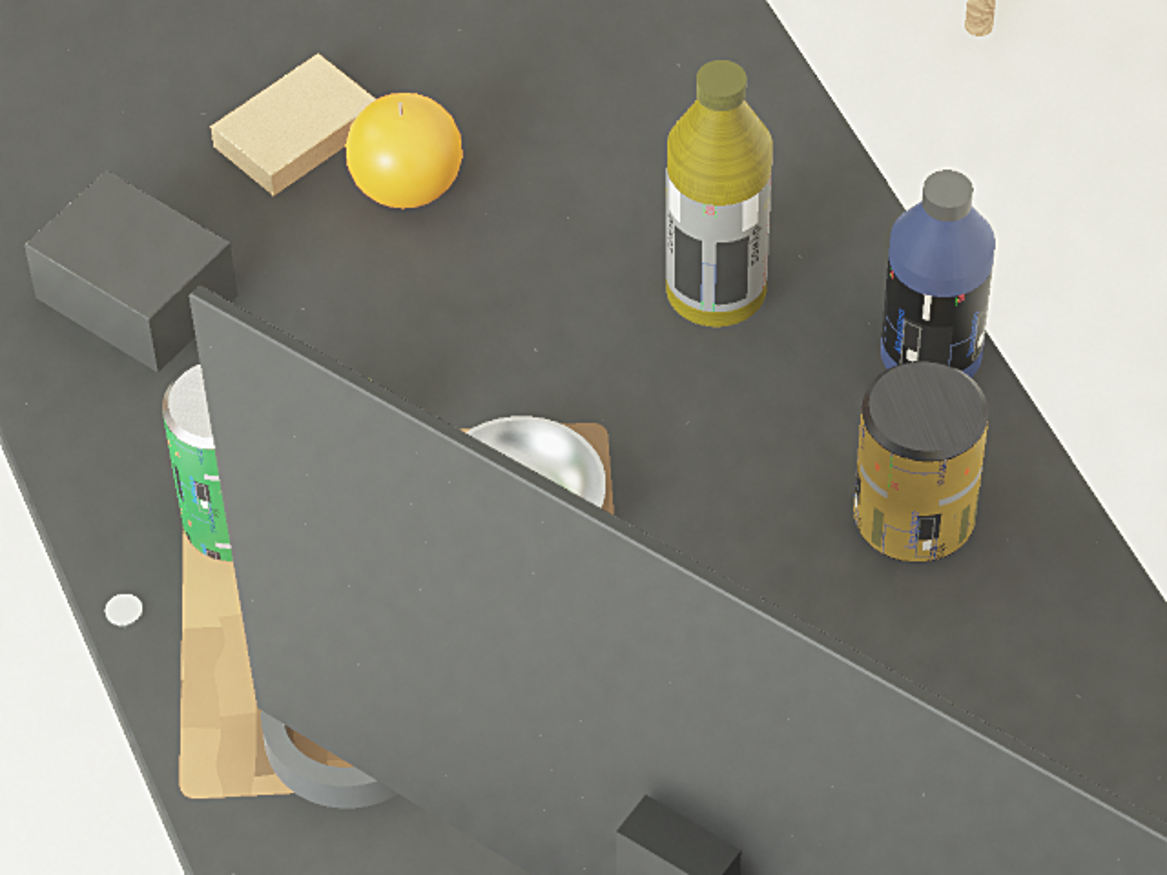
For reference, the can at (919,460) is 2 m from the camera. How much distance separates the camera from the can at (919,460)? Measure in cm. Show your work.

Depth = 200.0 cm, as given
There's nothing to calculate: the depth is 200.0 cm.
